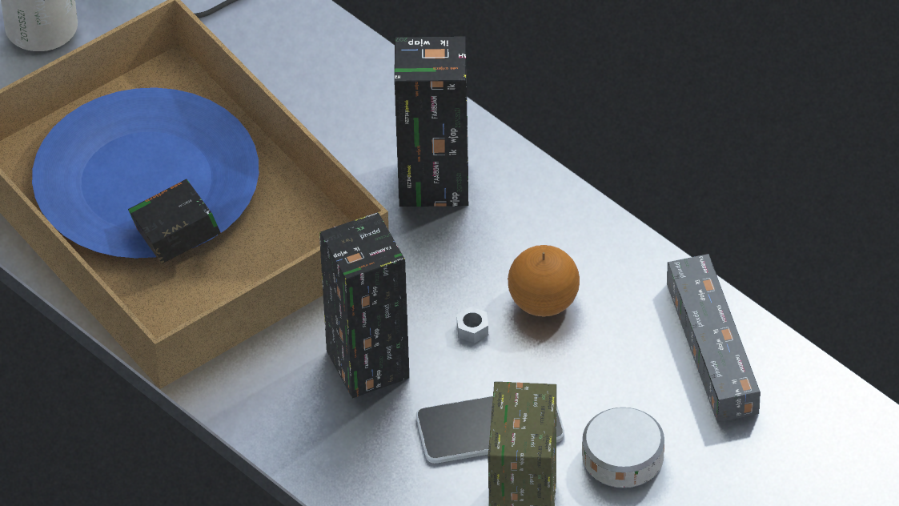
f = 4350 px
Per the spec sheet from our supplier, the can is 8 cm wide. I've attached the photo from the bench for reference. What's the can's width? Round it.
8 cm
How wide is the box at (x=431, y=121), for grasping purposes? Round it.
approximately 7 cm
